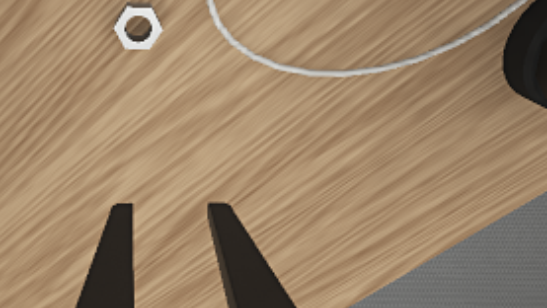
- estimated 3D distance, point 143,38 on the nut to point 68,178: 0.12 meters.
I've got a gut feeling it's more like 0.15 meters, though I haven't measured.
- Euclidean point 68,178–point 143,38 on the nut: 0.12 meters.
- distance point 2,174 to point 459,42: 0.32 meters.
